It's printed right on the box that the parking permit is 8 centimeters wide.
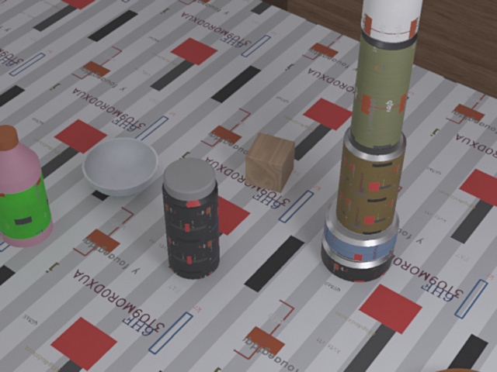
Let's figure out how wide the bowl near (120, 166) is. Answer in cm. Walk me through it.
Distance ~ 115.0 cm
Edges: (82, 166), (158, 166)
Apparent span = 158 - 82 = 76 px
Focal length ~ 900 px
Physical span = distance * apparent span / focal length = 115.0 * 76 / 900 = 9.7 cm
